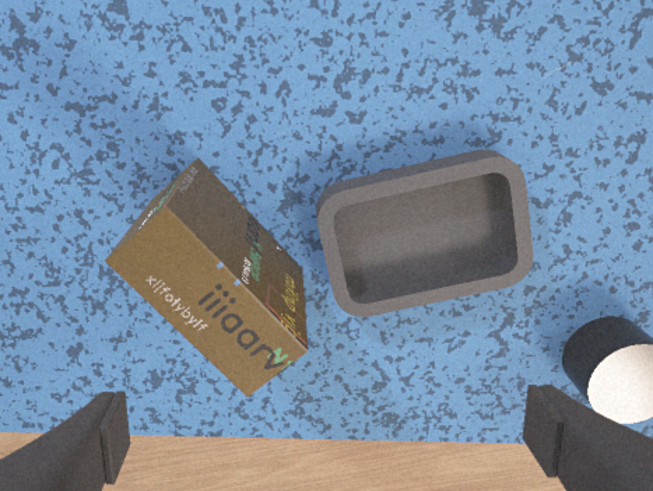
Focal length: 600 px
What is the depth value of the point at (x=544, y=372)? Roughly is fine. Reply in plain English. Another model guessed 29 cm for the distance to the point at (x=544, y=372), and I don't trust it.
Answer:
Depth: 37 cm.
